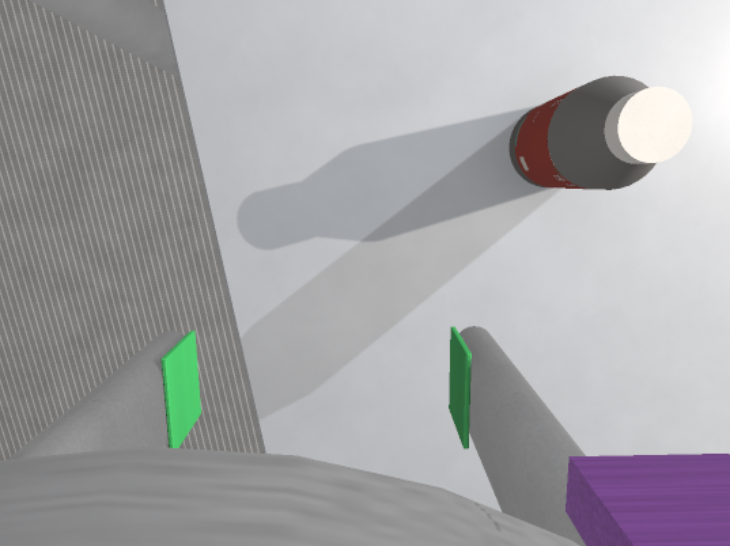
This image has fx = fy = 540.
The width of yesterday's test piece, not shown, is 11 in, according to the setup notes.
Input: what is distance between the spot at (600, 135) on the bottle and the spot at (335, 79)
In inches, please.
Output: 6.9 in
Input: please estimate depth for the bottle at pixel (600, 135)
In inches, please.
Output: 9.2 in
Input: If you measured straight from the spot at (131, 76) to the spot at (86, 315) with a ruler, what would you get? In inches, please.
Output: 23.3 in
